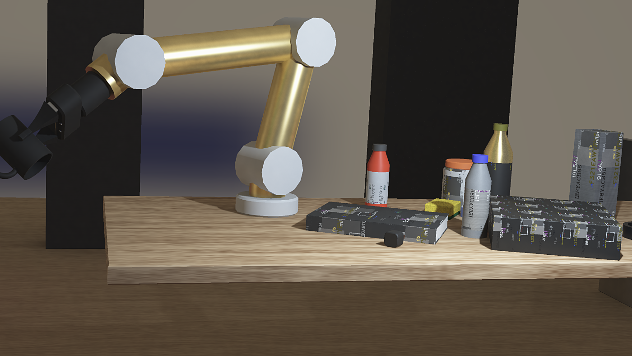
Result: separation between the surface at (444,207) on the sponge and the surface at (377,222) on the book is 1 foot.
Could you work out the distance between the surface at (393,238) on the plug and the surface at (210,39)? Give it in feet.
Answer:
1.9
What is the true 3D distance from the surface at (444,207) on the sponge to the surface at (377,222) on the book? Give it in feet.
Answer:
1
